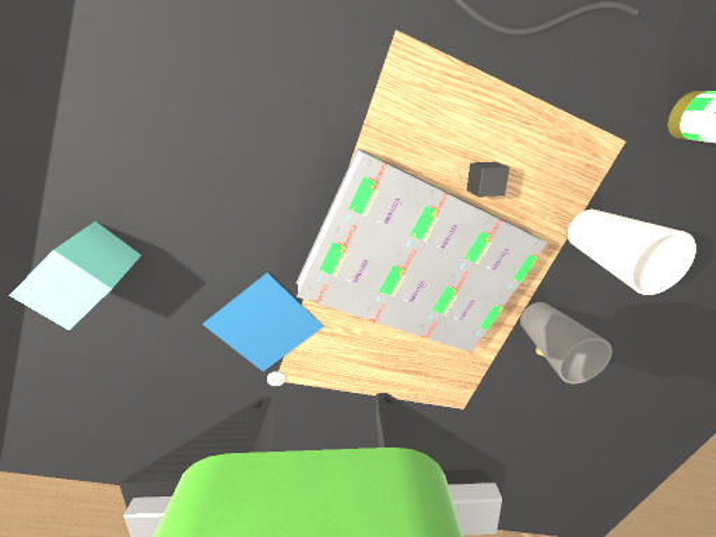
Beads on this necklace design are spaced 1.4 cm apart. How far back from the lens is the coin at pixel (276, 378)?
47.8 cm.
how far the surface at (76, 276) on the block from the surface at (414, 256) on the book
31.2 cm.
